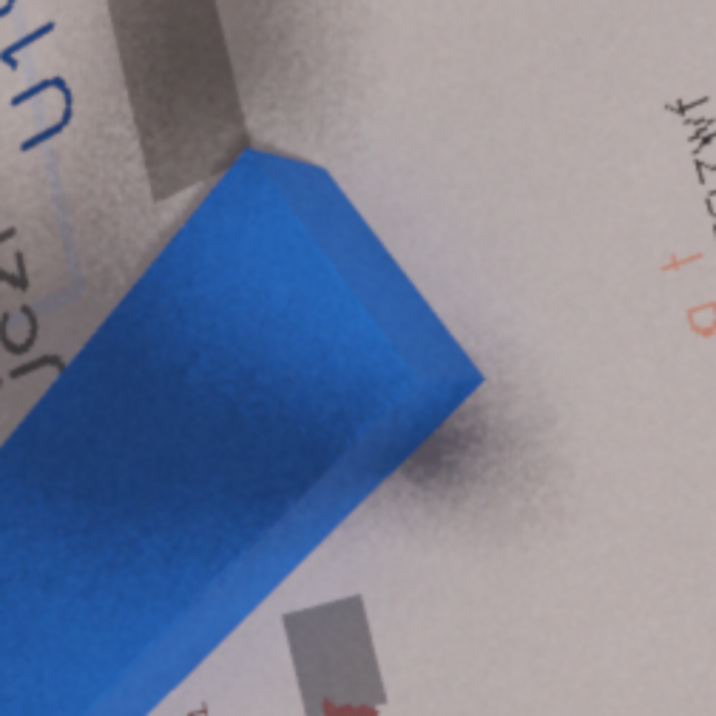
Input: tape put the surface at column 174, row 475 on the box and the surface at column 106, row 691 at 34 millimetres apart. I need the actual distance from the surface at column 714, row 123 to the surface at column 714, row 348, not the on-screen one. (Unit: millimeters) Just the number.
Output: 28
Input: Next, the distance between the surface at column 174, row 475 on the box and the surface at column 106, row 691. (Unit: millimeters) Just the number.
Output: 34
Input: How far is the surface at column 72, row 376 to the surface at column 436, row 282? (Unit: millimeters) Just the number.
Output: 55
